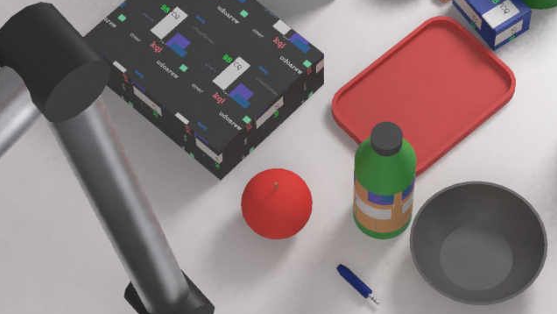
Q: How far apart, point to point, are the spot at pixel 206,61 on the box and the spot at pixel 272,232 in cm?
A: 19 cm
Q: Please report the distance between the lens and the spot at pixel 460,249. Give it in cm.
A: 200 cm
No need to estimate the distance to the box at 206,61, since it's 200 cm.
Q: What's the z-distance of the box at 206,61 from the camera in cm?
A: 200 cm
